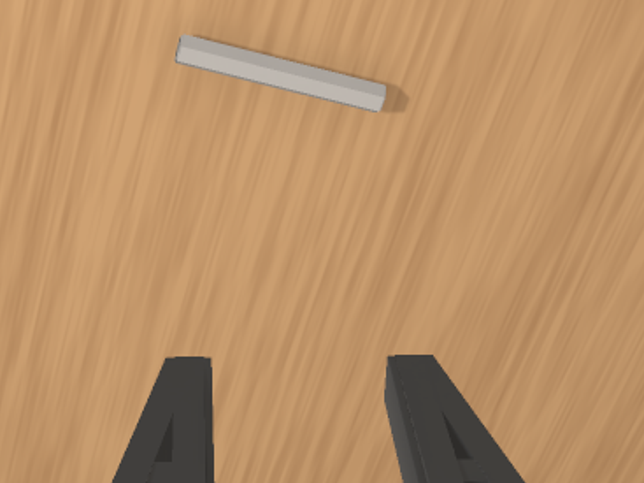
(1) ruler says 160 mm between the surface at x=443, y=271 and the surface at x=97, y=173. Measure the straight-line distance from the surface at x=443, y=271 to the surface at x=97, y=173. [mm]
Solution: I get 160 mm.
